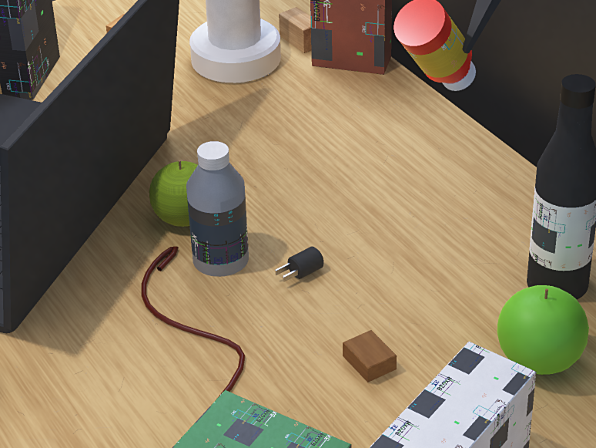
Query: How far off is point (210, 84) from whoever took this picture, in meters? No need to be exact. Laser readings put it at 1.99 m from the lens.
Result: 1.99 m
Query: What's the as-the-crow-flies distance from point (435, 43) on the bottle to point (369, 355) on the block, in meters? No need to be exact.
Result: About 0.37 m
